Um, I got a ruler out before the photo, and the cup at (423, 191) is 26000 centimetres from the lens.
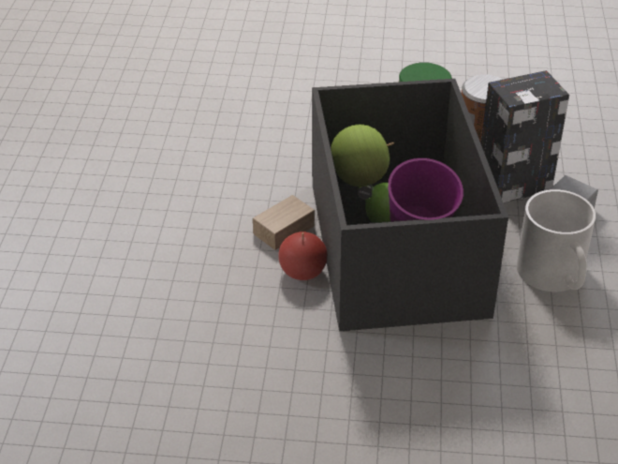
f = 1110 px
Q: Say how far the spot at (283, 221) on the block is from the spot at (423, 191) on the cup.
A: 22 centimetres
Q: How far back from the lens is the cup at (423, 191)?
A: 26000 centimetres can't be right. It looks like about 139 centimetres.
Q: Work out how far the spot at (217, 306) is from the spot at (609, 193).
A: 60 centimetres
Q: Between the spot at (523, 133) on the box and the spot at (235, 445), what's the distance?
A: 59 centimetres
